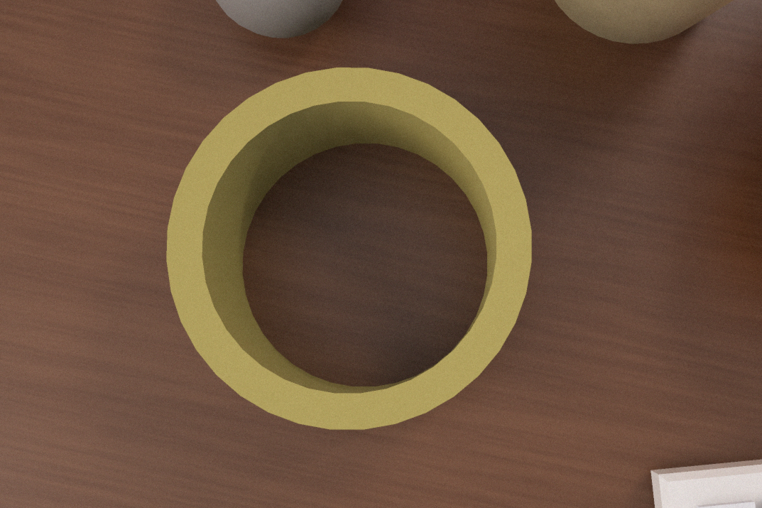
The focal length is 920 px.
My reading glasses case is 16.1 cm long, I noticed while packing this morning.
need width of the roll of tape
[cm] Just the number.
9.4

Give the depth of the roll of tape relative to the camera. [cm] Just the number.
25.9

